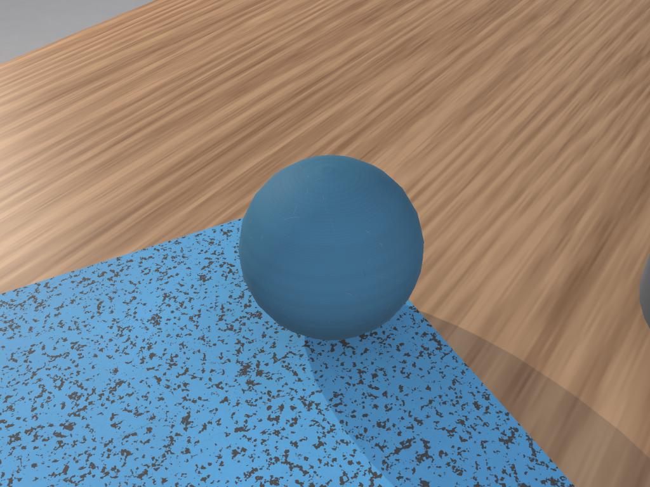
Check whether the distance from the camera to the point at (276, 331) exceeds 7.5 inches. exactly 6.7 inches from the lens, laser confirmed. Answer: No.
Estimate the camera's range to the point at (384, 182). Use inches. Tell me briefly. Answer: The range from the camera to the point at (384, 182) is 5.9 inches.
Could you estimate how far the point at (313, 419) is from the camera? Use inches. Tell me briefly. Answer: The range from the camera to the point at (313, 419) is 5.9 inches.
